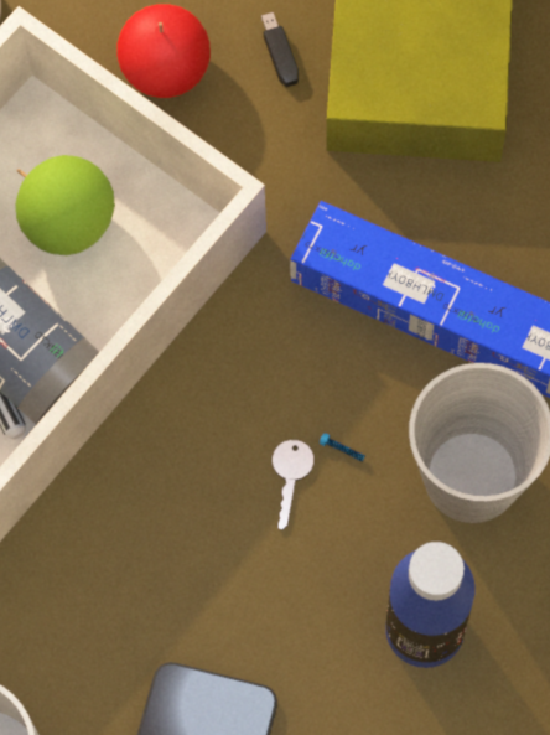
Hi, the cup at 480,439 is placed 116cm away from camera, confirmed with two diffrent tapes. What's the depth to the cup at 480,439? 116cm
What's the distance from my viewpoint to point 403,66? about 119cm
